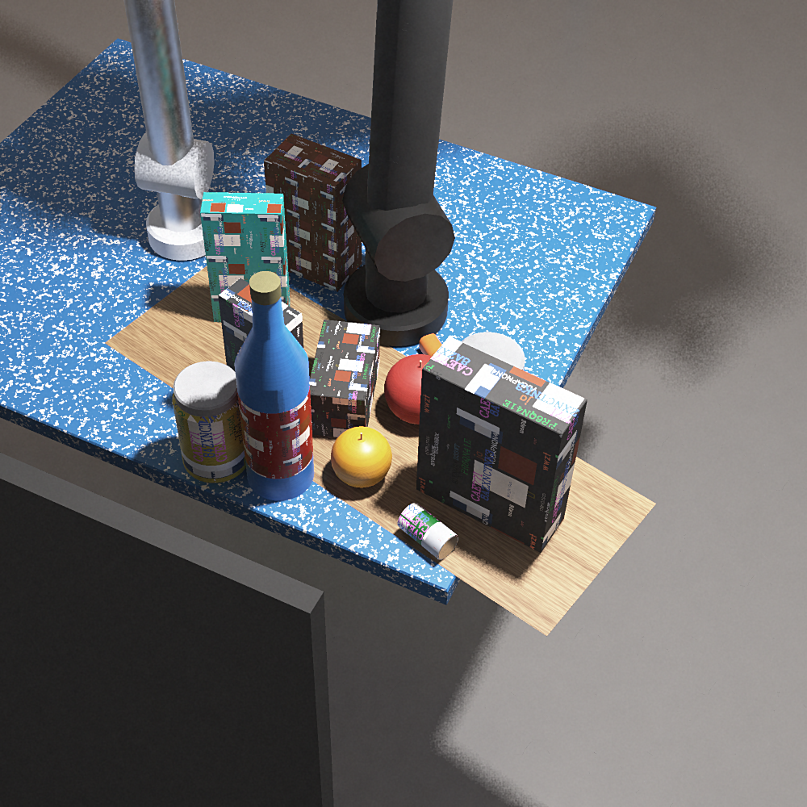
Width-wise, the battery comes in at 0.03 m.
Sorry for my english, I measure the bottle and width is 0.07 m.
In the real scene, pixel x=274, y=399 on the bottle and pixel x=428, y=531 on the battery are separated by 0.21 m, point to point.
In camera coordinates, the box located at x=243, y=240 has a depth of 1.44 m.
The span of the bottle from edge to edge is 0.07 m.
